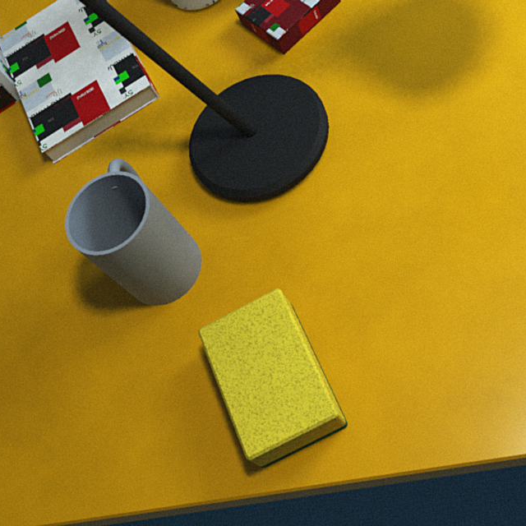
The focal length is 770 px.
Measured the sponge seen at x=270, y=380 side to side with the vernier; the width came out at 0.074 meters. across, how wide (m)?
0.074 meters
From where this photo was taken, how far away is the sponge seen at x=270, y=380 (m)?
approx. 0.554 meters
